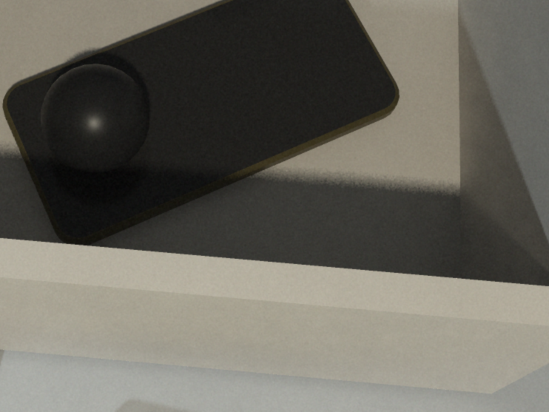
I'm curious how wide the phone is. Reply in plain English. In reality, the phone is 7.5 centimetres wide.
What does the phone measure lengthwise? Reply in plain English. Along its longest axis, the phone measures 15.5 centimetres.
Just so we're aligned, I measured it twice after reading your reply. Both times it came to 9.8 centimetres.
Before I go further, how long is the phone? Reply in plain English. The overall length of the phone works out to 9.8 centimetres.
